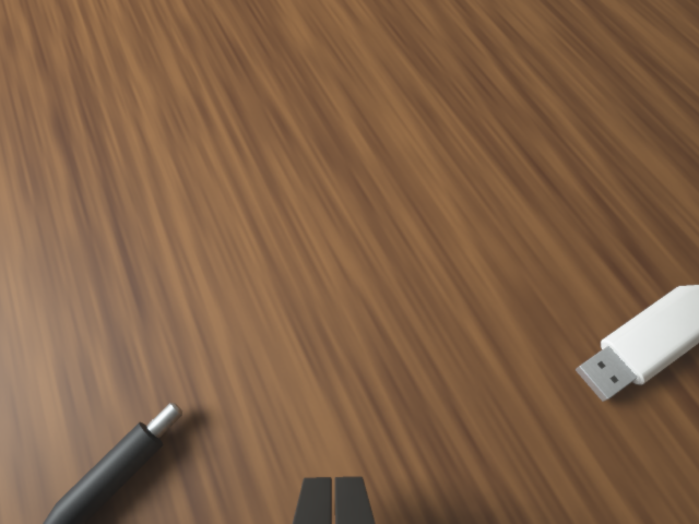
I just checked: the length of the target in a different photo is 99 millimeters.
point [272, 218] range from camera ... 198 millimeters
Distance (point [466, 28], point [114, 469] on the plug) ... 223 millimeters
